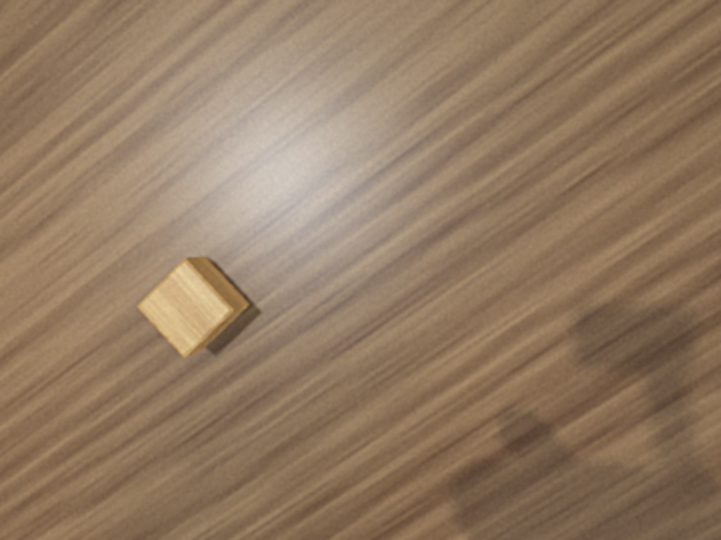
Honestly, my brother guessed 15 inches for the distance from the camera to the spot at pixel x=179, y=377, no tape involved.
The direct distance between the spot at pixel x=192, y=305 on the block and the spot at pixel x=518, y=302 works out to 5.7 inches.
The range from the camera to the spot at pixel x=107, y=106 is 12.7 inches.
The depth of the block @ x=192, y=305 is 11.5 inches.
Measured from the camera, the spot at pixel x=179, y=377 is 12.8 inches away.
